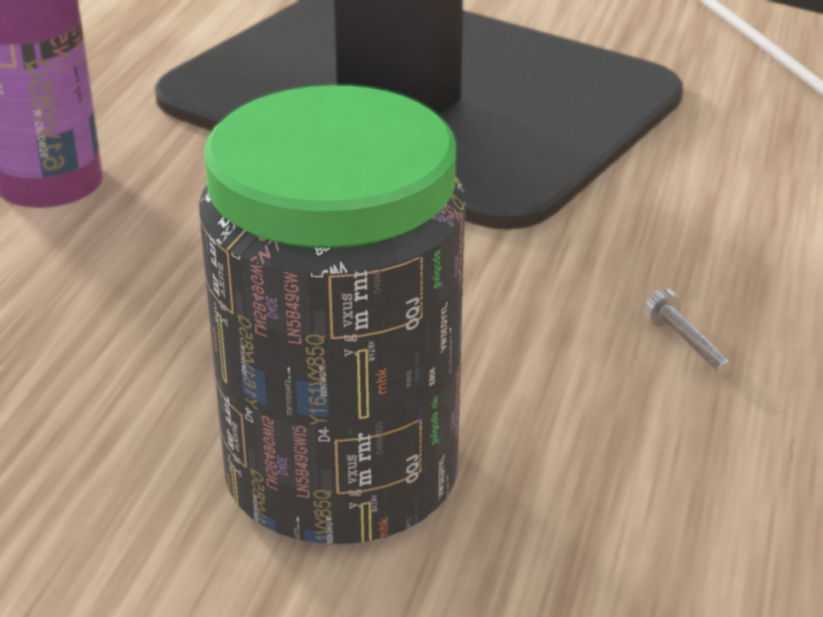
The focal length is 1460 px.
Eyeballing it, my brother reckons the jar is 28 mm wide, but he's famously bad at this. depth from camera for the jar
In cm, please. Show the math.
Real size ≈ 7.5 cm
Edge pixels: (209, 315), (461, 315)
Size in the image = 461 − 209 = 252 px
Depth = focal length × real size / size in the image = 1460 × 7.5 / 252 = 43.5 cm
